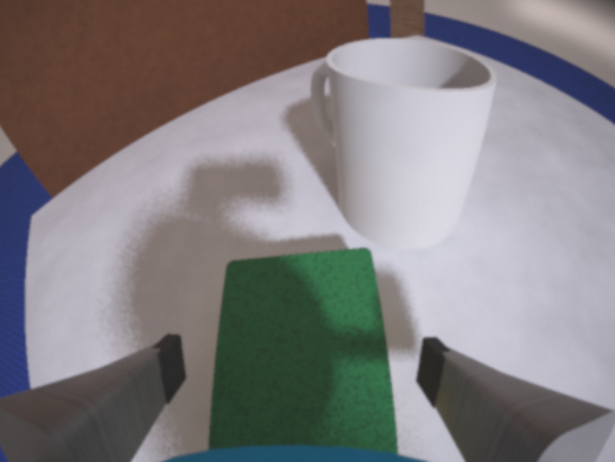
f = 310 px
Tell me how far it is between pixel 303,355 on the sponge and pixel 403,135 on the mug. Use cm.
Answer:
10.4
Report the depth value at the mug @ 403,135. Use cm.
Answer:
12.8
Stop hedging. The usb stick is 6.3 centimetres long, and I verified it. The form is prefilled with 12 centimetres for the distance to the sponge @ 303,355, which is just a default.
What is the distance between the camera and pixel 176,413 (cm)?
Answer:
13.3
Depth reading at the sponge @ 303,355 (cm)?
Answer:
11.9
